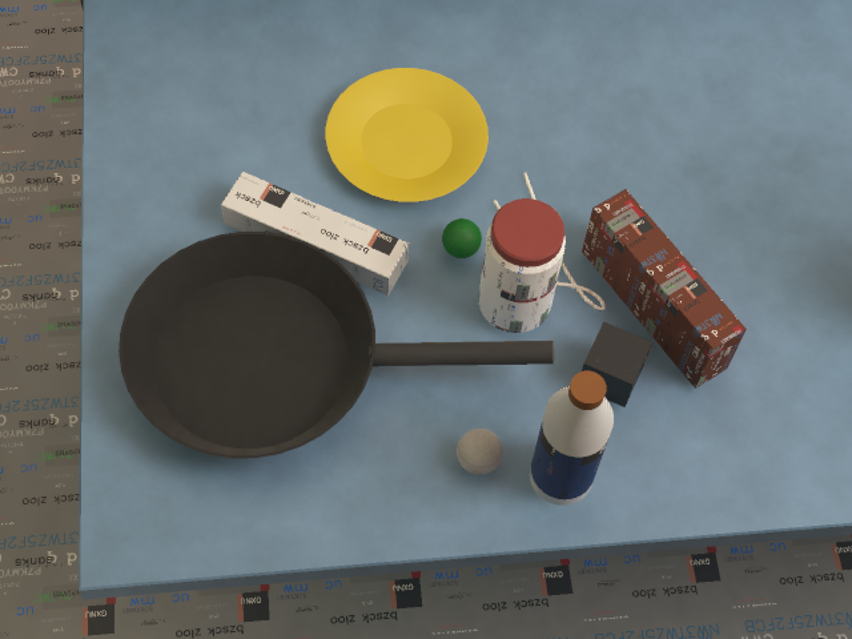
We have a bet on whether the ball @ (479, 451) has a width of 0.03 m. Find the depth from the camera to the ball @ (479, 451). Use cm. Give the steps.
True span ≈ 4.1 cm
Edge pixels: (463, 435), (495, 467)
Apparent span = √((495 - 463)² + (467 - 435)²) = 45 px
Focal length ≈ 1500 px
Distance = focal length × true span / apparent span = 1500 × 4.1 / 45 = 136.7 cm
